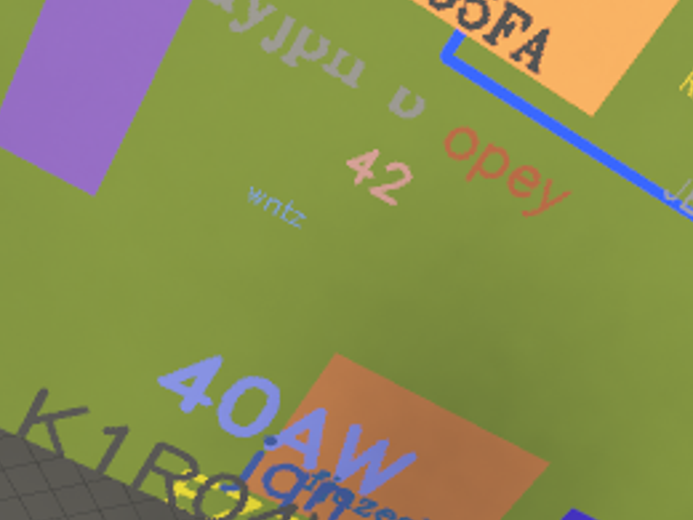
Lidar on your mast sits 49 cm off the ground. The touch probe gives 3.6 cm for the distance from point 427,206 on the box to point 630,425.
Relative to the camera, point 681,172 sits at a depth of 10.1 cm.
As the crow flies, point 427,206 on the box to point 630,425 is 3.6 cm.
